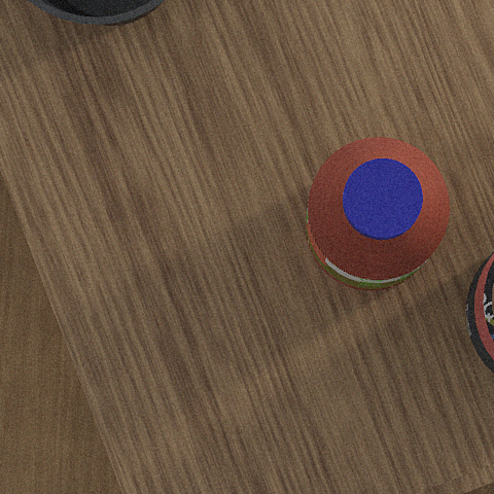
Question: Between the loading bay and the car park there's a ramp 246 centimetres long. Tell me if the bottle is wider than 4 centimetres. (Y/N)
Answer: Y

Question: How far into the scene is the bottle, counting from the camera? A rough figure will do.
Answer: Roughly 98 centimetres

